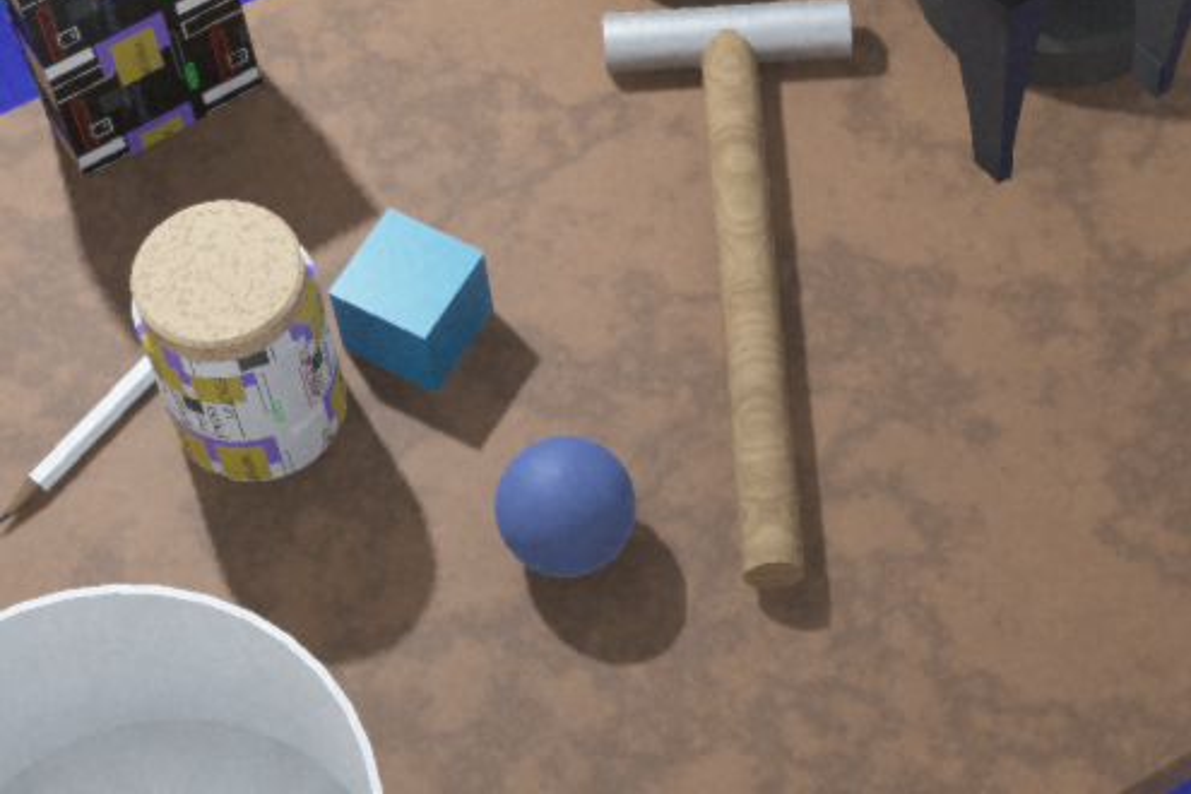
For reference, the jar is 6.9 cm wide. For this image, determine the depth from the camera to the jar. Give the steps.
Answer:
Actual span = 6.9 cm (as stated)
Edge pixels: (151, 364), (325, 317)
Span in pixels = √((325 − 151)² + (364 − 317)²) = 180 px
Focal length ≈ 2870 px
Depth = focal length × actual span ÷ span in pixels = 2870 × 6.9 ÷ 180 = 110.0 cm
